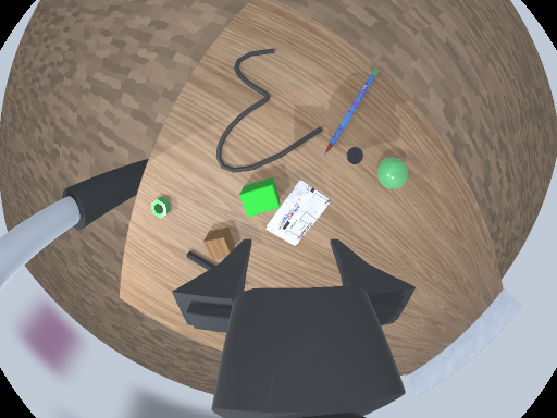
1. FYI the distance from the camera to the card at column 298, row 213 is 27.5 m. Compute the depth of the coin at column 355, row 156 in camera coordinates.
The camera is 24.5 cm from the coin at column 355, row 156.
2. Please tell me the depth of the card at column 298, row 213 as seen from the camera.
That 27.5 m doesn't fit this picture. I'd estimate 27.5 cm.
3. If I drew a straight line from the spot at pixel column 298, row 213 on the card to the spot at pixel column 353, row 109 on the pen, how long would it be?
The distance is about 15.8 cm.
